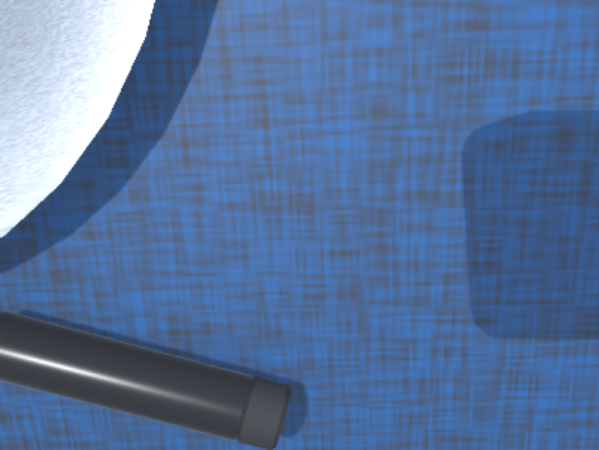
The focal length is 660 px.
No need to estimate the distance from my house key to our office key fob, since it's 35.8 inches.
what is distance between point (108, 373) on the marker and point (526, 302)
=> around 3.9 inches
